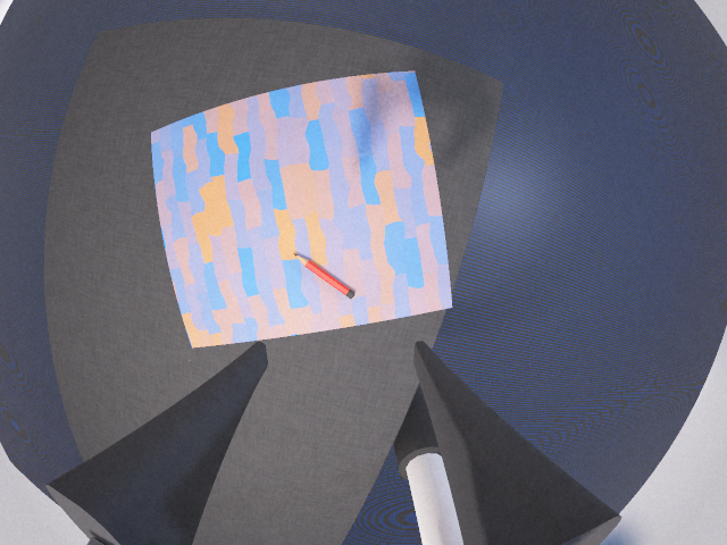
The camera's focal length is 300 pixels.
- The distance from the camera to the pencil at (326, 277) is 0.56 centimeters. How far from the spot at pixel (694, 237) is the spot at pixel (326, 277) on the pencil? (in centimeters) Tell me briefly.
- They're about 282.3 centimeters apart.
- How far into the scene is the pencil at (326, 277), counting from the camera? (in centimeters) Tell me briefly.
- It looks closer to 35.7 centimeters, so I'd double-check that 0.56 centimeters.
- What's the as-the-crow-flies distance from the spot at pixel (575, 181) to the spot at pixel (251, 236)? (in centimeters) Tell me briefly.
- 148.5 centimeters or so.
